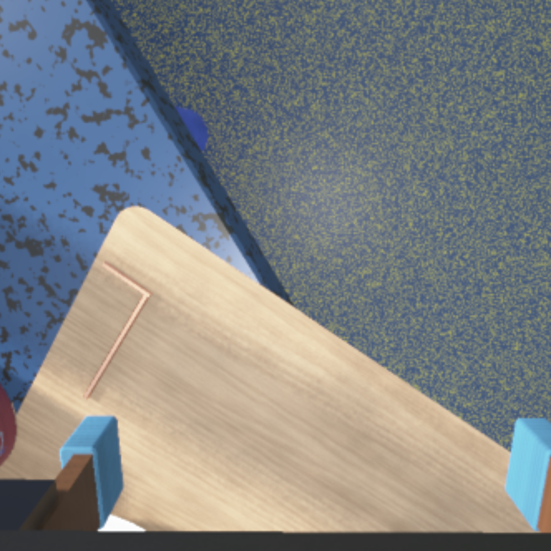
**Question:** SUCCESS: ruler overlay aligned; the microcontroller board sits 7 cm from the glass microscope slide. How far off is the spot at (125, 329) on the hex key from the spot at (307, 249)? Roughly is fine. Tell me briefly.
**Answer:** About 78 cm apart.

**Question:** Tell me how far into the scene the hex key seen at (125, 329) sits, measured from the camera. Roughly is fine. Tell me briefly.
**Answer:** 25 cm, roughly.

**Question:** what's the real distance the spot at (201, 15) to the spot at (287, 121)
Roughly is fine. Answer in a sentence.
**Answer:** My estimate is 23 cm.

